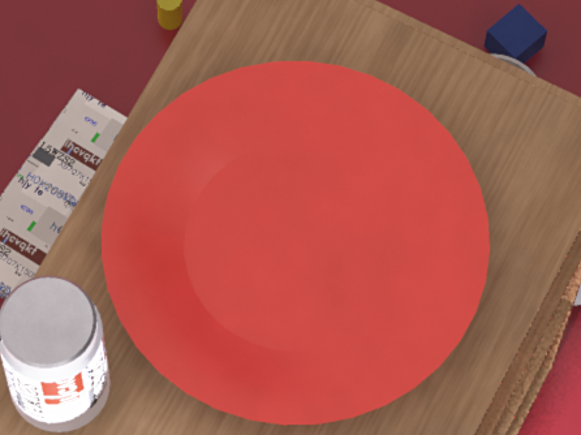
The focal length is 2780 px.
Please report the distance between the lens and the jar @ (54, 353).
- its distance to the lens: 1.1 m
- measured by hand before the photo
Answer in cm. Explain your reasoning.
Depth ≈ 110.0 cm, as given
So the depth is 110.0 cm.
